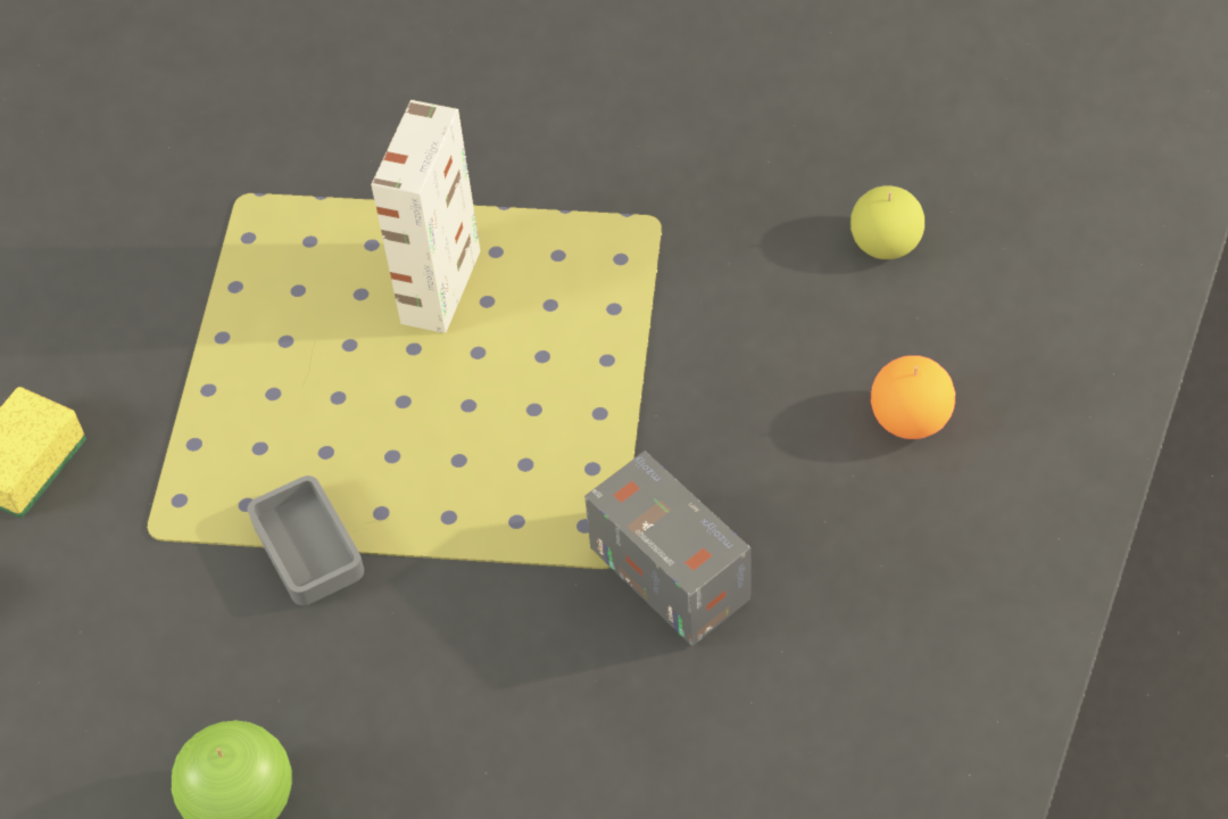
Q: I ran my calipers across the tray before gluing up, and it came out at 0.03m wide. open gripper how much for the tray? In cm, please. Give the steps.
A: Physical size = 3.0 cm (given)
Answer: 3.0 cm
